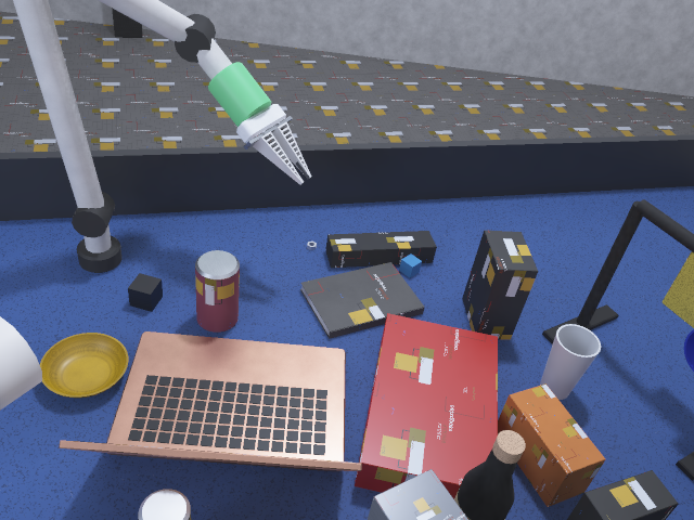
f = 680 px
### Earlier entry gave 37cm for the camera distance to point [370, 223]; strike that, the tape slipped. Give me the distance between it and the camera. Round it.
Roughly 135cm.

